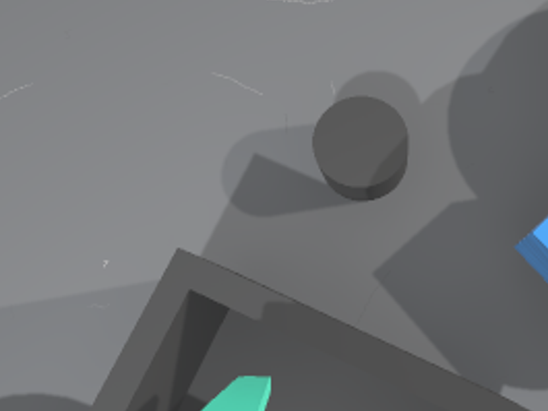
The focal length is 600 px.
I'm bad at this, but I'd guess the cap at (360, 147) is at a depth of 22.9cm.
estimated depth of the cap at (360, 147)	18.1cm
